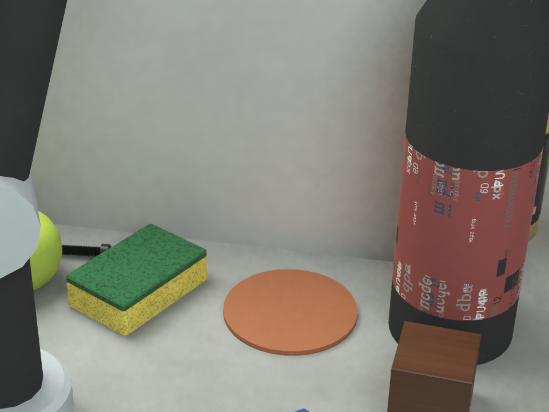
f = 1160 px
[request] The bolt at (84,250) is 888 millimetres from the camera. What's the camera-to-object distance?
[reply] 888 millimetres
